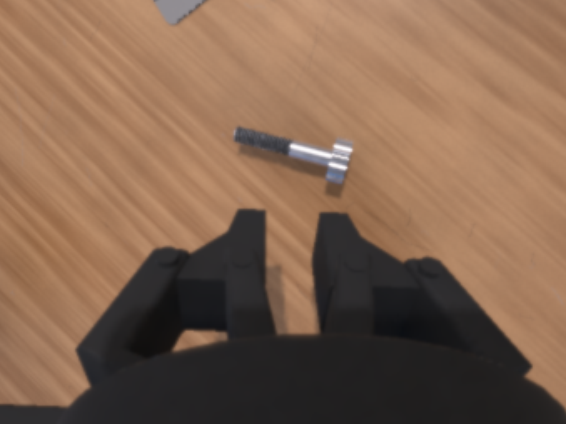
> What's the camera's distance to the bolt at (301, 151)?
13.3 cm
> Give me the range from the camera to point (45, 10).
14.7 cm
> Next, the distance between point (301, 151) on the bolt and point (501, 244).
7 cm
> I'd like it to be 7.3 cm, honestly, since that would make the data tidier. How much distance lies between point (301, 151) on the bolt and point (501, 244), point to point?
7 cm
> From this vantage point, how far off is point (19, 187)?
16.7 cm
